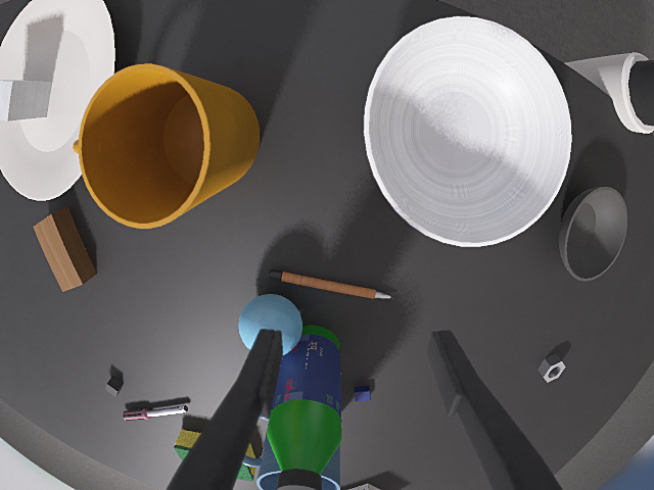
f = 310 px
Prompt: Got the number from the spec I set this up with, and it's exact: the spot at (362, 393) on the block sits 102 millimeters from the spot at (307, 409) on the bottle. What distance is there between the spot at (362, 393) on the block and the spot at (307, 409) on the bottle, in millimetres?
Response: 102 millimeters

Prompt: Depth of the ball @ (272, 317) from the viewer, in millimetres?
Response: approx. 176 millimeters

